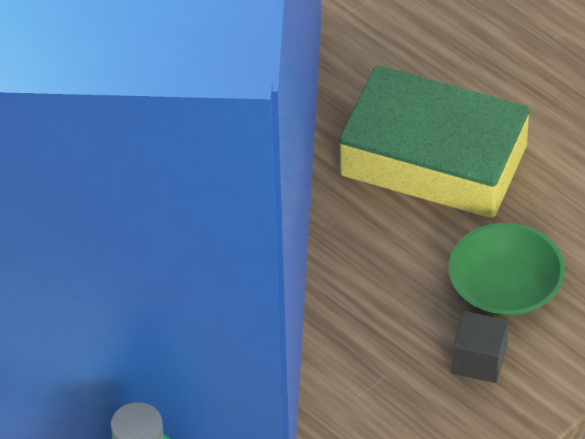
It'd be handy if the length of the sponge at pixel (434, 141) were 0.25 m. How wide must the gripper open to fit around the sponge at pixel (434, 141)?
0.08 m
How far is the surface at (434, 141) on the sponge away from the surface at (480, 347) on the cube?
0.17 m
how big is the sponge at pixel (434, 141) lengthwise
0.12 m
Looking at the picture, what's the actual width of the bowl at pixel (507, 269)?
0.08 m
